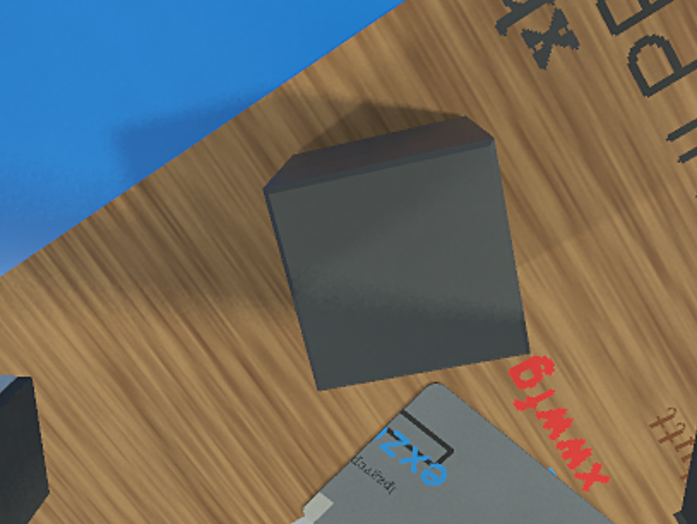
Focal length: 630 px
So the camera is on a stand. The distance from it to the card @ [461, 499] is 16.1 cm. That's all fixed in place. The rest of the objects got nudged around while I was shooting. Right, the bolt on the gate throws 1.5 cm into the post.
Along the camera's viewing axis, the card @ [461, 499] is 16.1 cm out.
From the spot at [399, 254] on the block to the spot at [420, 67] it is 4.7 cm.
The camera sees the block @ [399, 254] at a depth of 10.3 cm.
